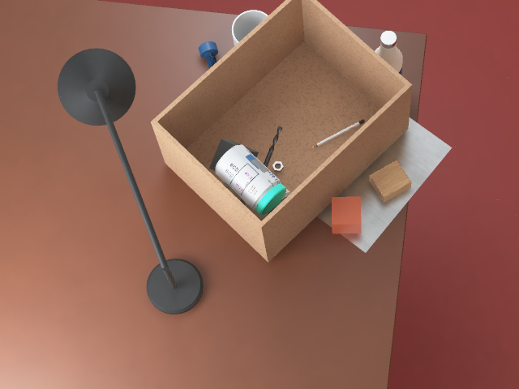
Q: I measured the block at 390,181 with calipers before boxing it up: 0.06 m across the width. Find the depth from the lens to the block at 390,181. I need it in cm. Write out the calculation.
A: Actual span = 6.0 cm, as given
Edge pixels: (375, 189), (405, 172)
Span in pixels = √((405 - 375)² + (189 - 172)²) = 34 px
Focal length ≈ 1430 px
Distance = focal length × actual span / span in pixels = 1430 × 6.0 / 34 = 252.4 cm
